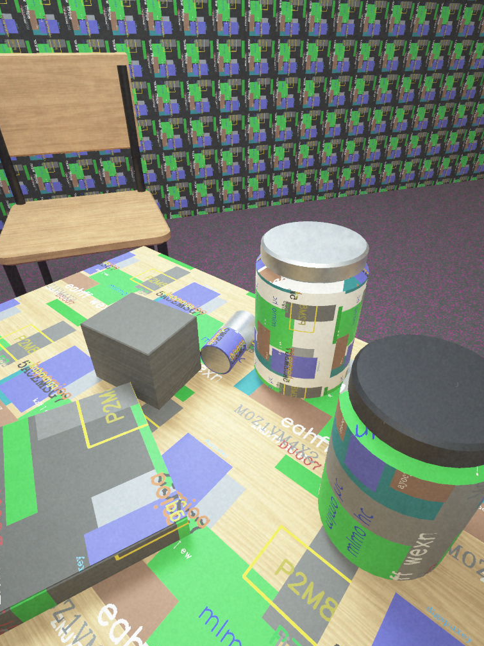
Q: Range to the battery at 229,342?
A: 0.339 m
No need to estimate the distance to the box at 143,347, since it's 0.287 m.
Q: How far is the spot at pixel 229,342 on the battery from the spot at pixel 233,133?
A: 2.177 m
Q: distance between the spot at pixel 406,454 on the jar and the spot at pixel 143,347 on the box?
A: 0.197 m
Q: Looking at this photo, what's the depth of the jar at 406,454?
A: 0.156 m
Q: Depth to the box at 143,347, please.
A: 0.287 m
